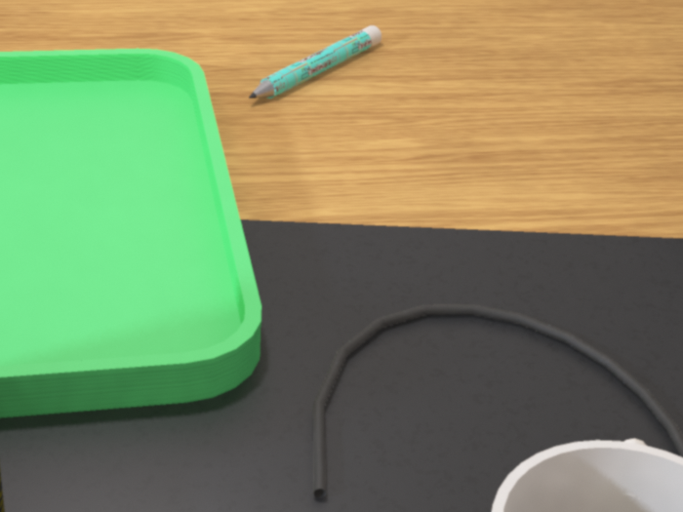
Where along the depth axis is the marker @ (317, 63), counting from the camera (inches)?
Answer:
Approx. 31.9 inches
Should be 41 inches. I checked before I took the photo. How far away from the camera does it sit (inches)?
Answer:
41 inches
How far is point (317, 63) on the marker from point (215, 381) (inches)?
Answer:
Approx. 16.3 inches
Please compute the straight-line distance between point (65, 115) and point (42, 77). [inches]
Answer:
Approx. 2.3 inches
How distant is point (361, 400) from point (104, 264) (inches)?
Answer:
Approx. 7.7 inches
